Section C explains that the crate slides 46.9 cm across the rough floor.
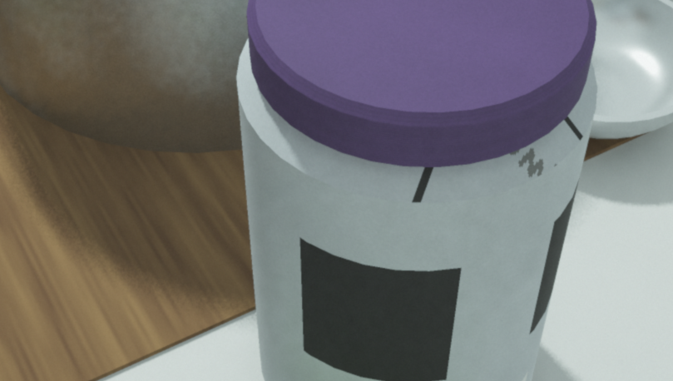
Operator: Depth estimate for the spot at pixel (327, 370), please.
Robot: 27.3 cm
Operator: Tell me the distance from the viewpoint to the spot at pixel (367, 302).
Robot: 24.6 cm
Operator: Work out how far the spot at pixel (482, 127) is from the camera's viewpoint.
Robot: 21.1 cm
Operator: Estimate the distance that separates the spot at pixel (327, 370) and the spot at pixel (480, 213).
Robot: 7.1 cm
